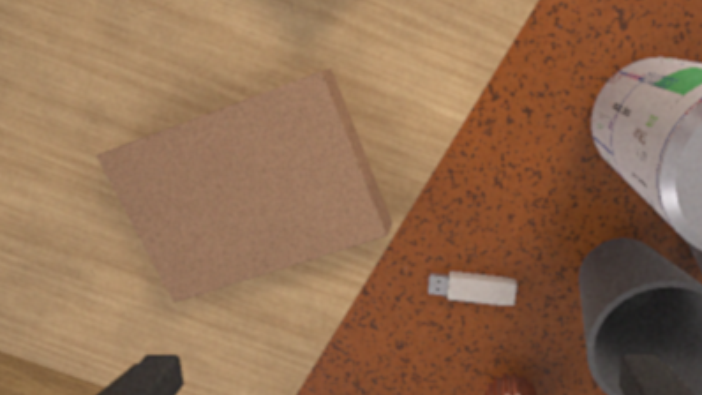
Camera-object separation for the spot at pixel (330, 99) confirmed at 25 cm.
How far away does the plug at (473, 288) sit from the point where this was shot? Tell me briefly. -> The camera is 27 cm from the plug at (473, 288).
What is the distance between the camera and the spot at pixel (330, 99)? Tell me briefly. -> 25 cm, going by the figure you gave.
